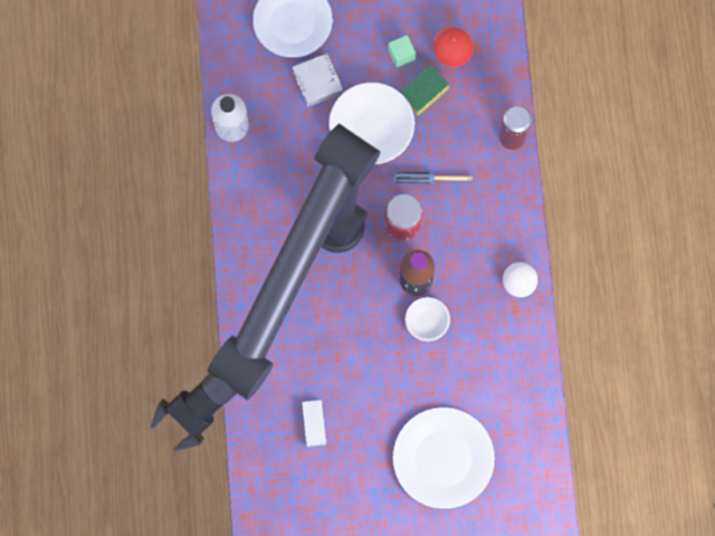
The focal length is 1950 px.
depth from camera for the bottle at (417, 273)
The bottle at (417, 273) sits about 3.66 metres away.
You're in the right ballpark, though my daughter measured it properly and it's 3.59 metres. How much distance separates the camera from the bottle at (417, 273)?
The answer is 3.59 metres.
